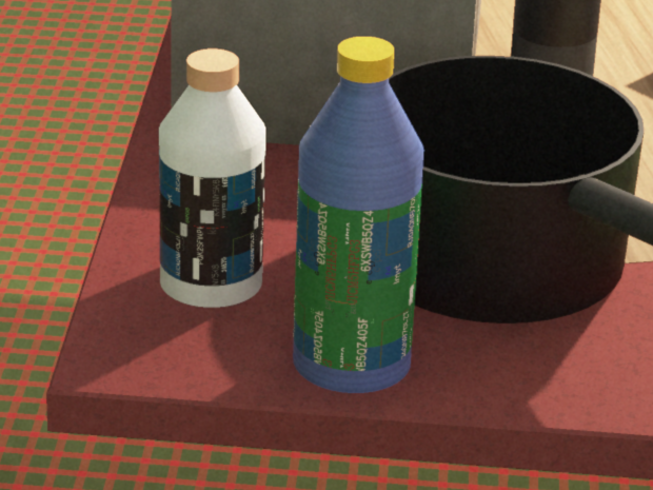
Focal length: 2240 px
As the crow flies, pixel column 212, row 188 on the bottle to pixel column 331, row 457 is 109 centimetres.
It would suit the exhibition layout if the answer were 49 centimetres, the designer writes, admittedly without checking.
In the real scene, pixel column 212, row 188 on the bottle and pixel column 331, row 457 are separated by 109 centimetres, point to point.
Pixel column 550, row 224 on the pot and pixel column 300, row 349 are 16 centimetres apart.
